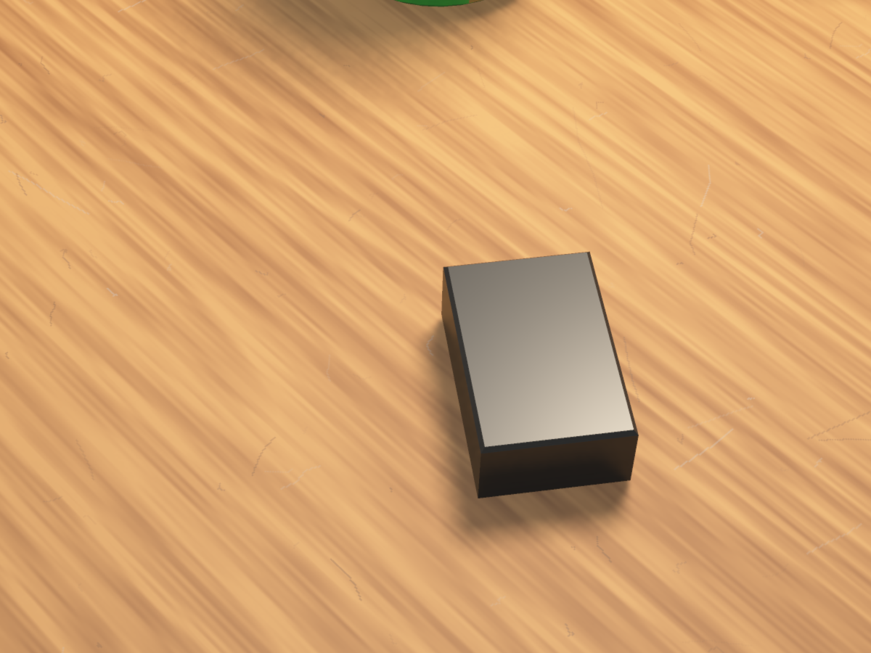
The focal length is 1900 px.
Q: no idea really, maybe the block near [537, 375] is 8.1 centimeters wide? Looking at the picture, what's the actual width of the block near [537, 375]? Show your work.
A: Distance ≈ 47.4 cm
Opposite edges: (457, 389), (617, 357)
Size in the image = √((617 − 457)² + (389 − 357)²) = 163 px
Real size = distance × size in the image / focal length = 47.4 × 163 / 1900 = 4.1 cm
